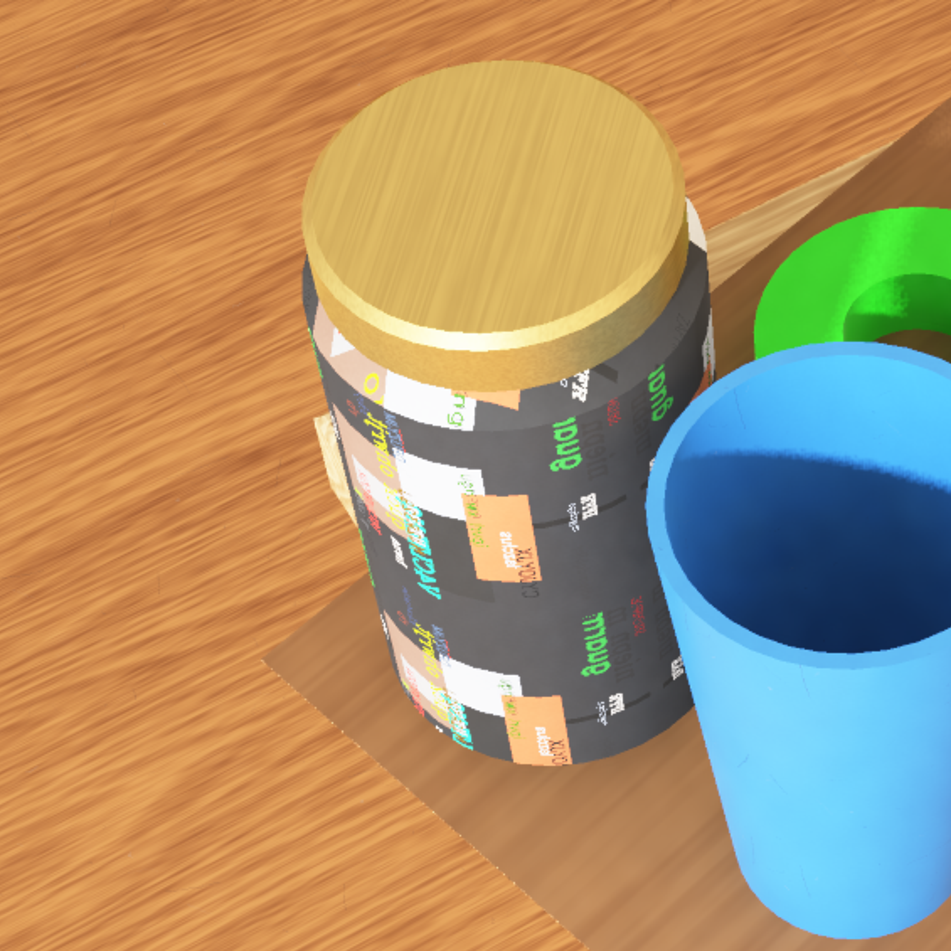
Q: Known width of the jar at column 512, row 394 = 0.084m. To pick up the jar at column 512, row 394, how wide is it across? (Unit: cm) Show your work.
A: True size ≈ 8.4 cm (your figure)
There's nothing to calculate: the width is 8.4 cm.
